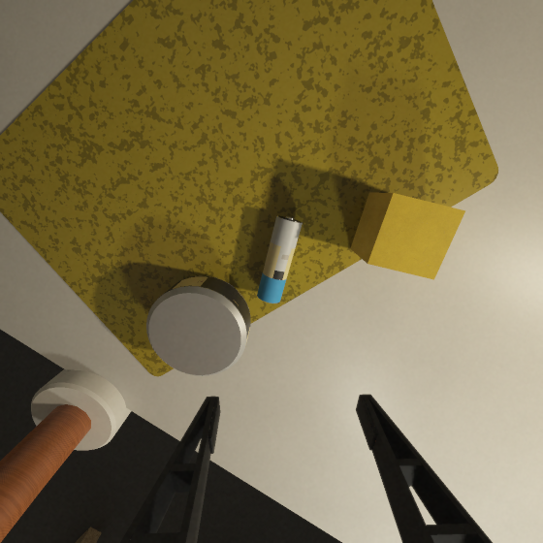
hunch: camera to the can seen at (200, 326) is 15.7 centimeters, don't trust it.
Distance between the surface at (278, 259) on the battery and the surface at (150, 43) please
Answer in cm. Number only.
17.8

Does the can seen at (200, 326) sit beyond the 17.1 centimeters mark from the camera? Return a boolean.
true

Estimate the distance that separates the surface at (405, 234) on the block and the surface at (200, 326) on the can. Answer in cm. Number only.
16.6

